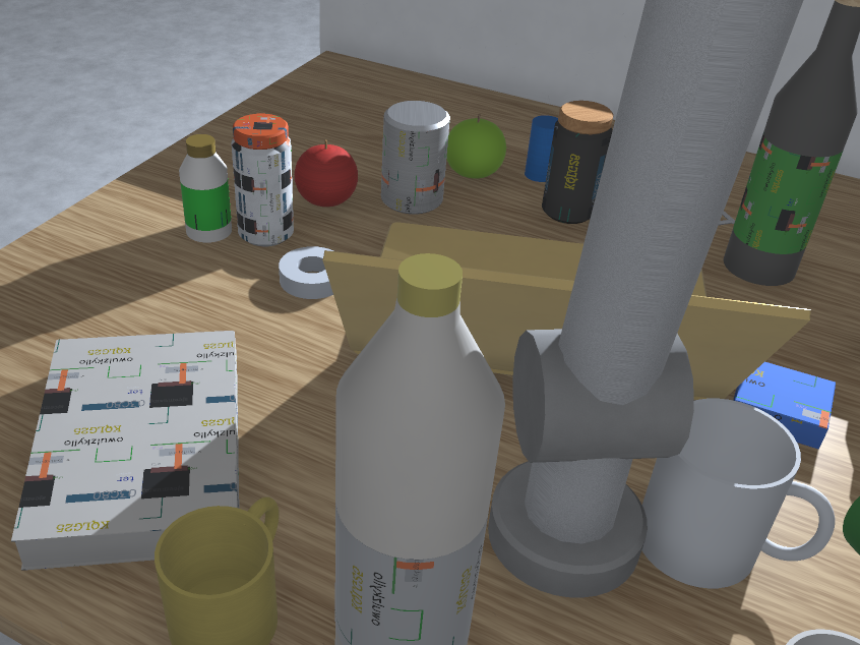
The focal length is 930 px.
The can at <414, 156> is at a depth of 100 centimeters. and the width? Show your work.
Depth = 100.0 cm (given)
Edges: (382, 156), (445, 158)
Span in pixels = √((445 − 382)² + (158 − 156)²) = 63 px
Real span = depth × span in pixels ÷ focal length = 100.0 × 63 ÷ 930 = 6.8 cm
